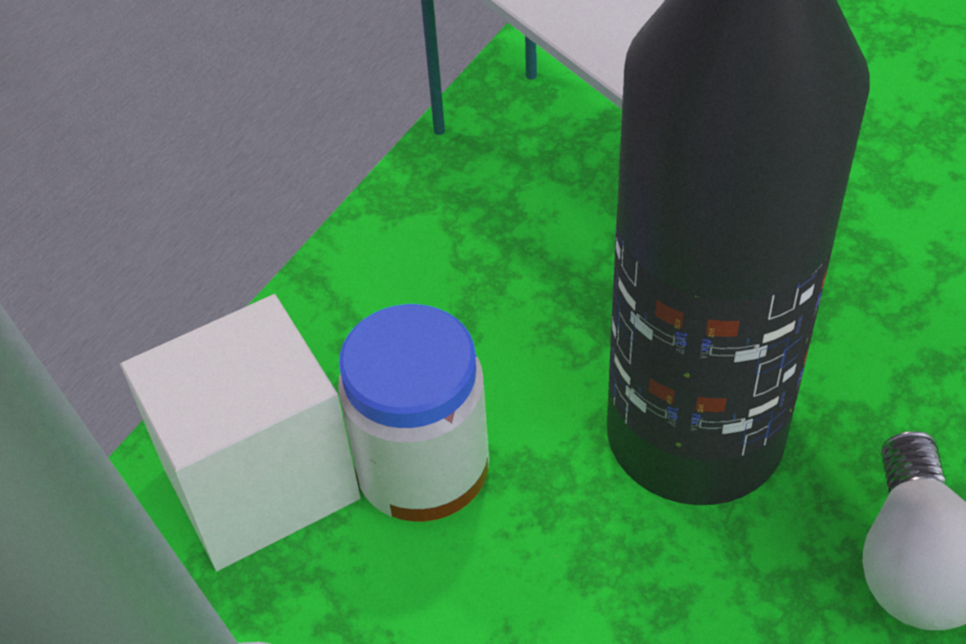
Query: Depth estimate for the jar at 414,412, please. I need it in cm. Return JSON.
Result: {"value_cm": 58.7}
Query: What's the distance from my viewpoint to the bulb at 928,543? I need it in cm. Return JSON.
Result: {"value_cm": 58.5}
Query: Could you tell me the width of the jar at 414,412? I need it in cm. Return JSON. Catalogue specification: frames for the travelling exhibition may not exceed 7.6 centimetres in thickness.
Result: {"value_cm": 6.1}
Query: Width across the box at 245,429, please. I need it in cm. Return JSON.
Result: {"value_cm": 7.8}
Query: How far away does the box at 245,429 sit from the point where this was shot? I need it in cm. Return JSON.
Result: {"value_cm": 58.8}
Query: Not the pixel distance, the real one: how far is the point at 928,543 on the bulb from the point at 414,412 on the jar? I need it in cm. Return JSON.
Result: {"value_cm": 22.1}
